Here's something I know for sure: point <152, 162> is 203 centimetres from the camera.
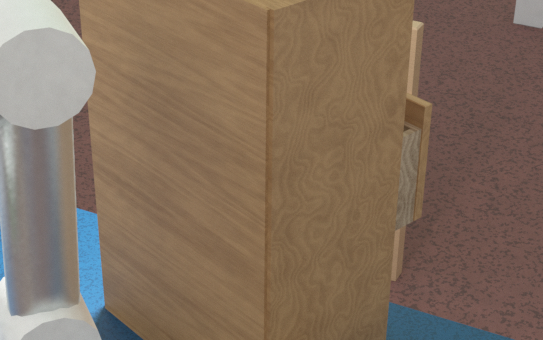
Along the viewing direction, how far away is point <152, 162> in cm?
Using the given value, 203 centimetres.
